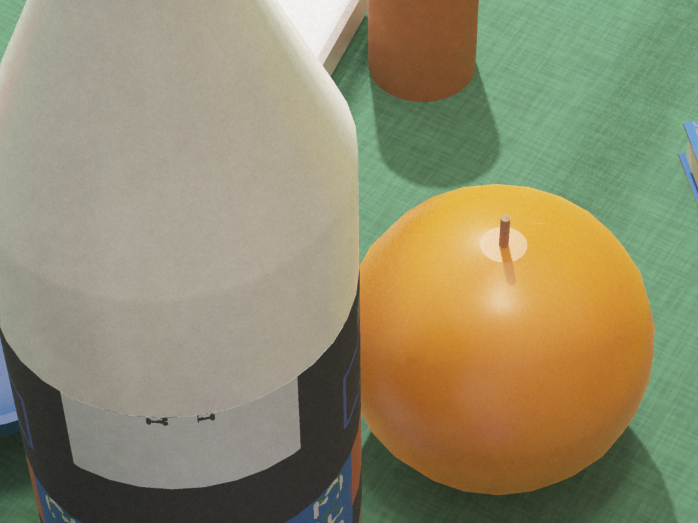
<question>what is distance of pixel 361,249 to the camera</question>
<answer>63.9 centimetres</answer>
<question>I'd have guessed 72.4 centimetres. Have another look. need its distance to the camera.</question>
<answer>63.9 centimetres</answer>
